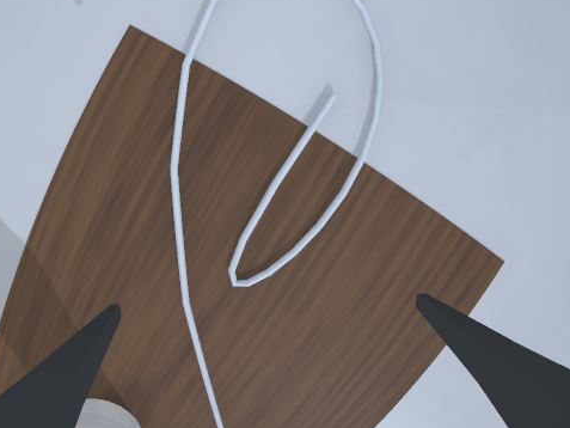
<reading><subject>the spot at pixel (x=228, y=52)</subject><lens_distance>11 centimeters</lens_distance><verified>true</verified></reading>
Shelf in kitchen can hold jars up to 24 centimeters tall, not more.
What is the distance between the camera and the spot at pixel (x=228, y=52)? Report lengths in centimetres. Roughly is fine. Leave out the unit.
11
